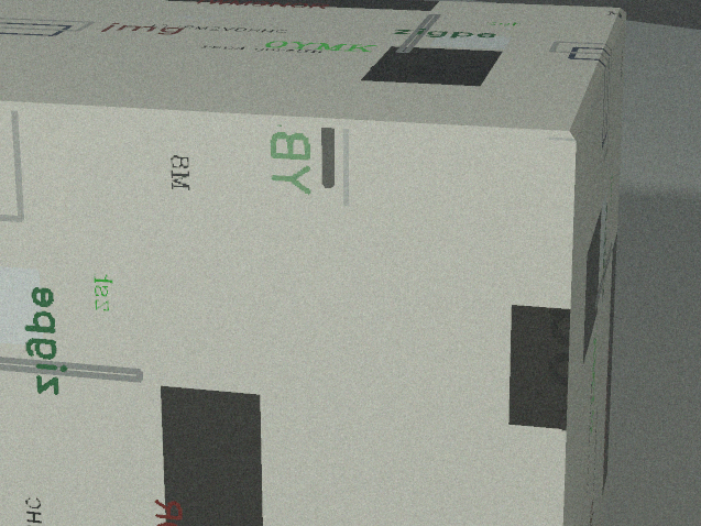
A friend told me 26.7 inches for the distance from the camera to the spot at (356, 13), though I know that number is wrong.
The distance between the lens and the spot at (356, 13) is 9.5 inches.
